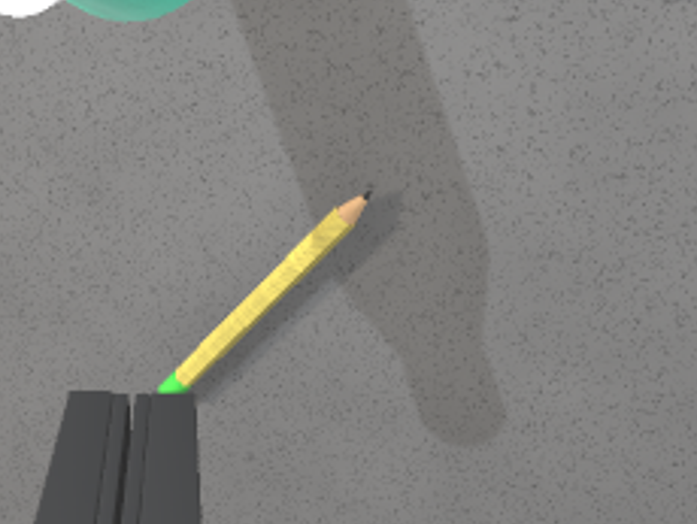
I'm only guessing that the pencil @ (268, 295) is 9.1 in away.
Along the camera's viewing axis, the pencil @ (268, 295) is 14.6 in out.
